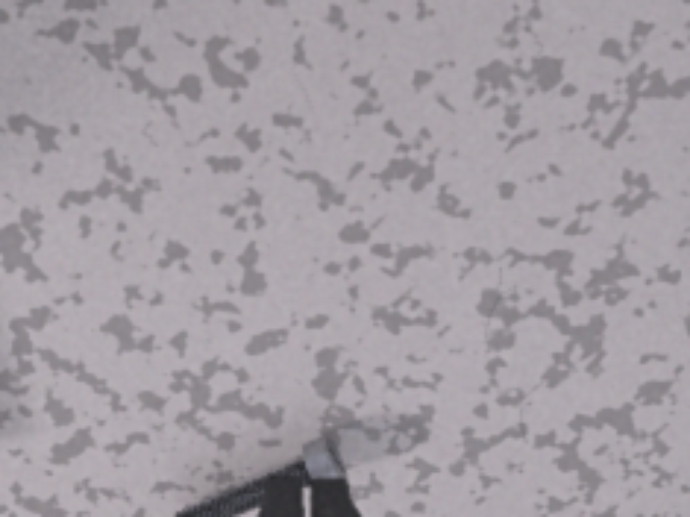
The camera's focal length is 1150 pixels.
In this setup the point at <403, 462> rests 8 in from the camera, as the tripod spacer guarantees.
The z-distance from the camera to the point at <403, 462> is 8 in.
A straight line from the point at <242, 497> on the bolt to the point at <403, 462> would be 1.1 in long.
